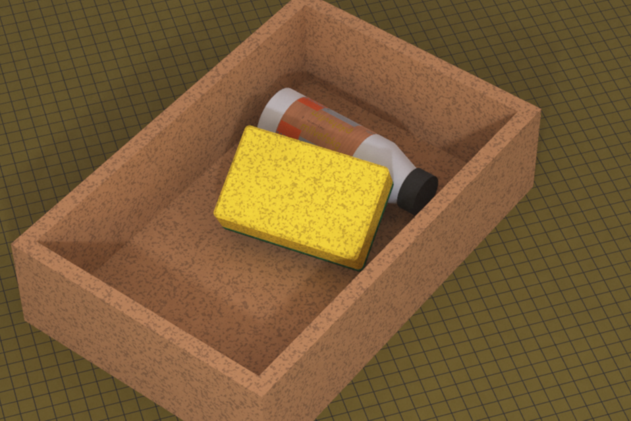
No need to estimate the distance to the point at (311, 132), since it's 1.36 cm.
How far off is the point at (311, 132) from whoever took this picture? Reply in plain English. I think there's been a mix-up: it looks like 1.36 m, not 1.36 cm.
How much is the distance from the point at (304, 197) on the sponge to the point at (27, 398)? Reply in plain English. Roughly 0.22 m.
